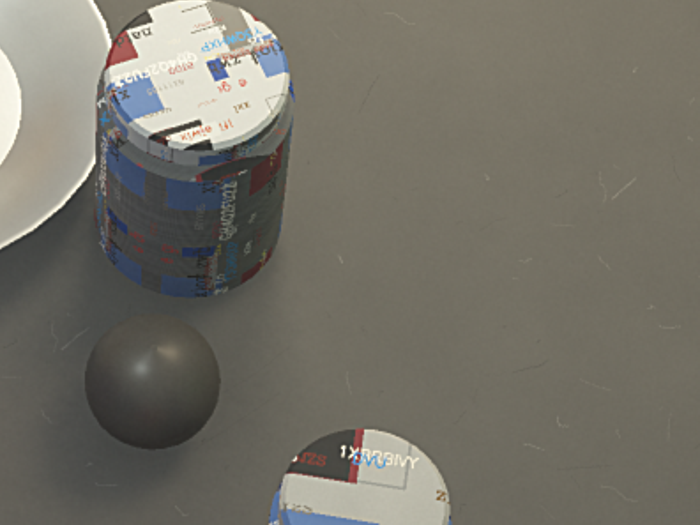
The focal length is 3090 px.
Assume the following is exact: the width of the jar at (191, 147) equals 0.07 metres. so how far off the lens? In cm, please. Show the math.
Physical span ≈ 7.0 cm (given)
Opposite edges: (96, 148), (289, 148)
Span in the image = 289 - 96 = 193 px
Depth = focal length · physical span / span in the image = 3090 · 7.0 / 193 = 112.1 cm
